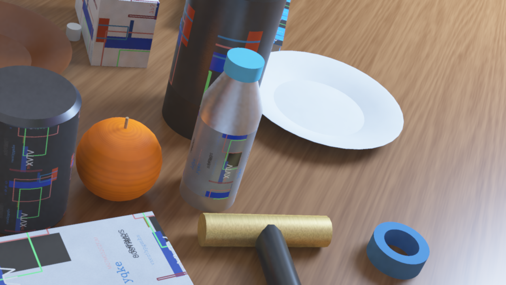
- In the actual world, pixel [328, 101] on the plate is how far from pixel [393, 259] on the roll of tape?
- 254 millimetres
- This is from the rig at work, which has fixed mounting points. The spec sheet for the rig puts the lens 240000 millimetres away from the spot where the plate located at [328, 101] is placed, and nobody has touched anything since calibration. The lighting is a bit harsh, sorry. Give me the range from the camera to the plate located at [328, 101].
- It looks closer to 819 millimetres, so I'd double-check that 240000 millimetres.
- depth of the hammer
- 585 millimetres
